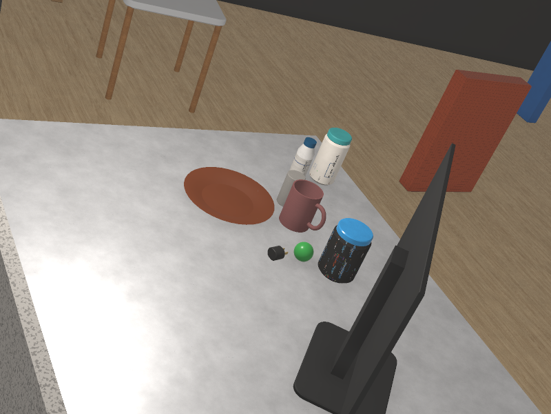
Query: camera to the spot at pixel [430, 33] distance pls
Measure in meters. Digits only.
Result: 5.39
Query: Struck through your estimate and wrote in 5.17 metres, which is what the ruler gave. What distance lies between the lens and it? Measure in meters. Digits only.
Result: 5.17
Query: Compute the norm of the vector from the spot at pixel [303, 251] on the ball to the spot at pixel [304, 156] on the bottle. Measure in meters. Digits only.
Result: 0.33
